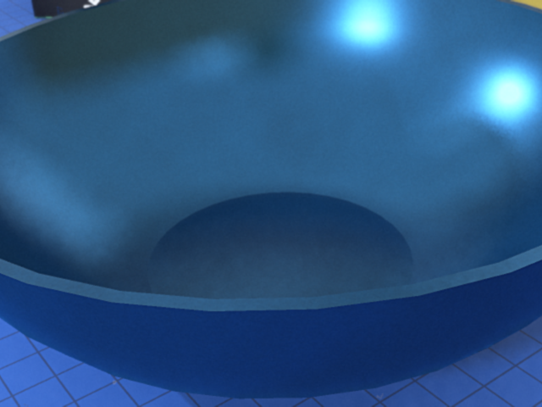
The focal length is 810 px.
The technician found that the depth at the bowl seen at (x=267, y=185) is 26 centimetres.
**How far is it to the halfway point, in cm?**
13 centimetres

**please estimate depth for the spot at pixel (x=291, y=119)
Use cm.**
Approx. 27.4 centimetres

